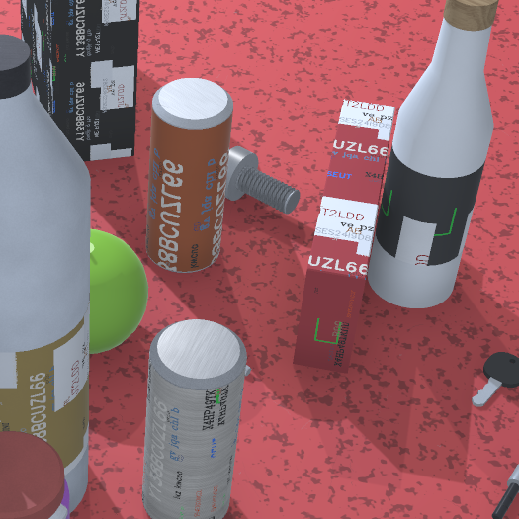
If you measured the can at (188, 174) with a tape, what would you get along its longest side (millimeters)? 138mm
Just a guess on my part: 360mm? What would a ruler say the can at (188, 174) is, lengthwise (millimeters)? 138mm
